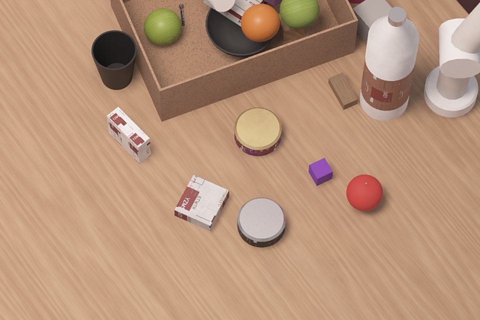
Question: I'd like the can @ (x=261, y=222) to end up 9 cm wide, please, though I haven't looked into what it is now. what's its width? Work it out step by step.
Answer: Distance from the camera ≈ 345.0 cm
Edges: (237, 222), (285, 222)
Size in pixels = 285 - 237 = 48 px
Focal length ≈ 1980 px
Actual size = distance from the camera * size in pixels / focal length = 345.0 * 48 / 1980 = 8.4 cm
